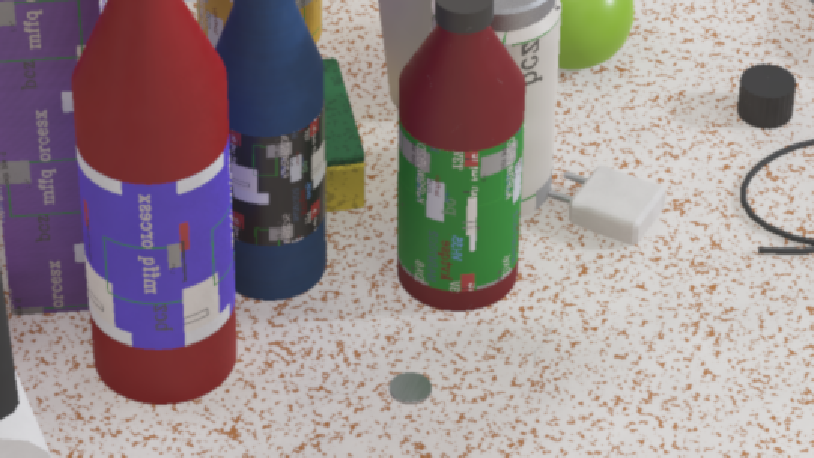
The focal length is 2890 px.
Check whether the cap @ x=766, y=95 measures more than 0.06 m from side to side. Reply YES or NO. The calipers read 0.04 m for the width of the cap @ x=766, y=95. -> NO
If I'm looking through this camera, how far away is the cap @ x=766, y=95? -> About 2.14 m
